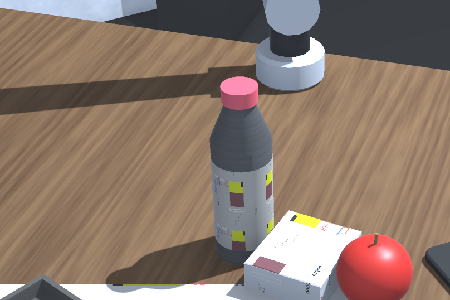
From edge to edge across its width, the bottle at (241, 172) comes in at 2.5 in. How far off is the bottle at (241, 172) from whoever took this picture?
approximately 44.8 in

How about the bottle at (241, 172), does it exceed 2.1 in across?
yep

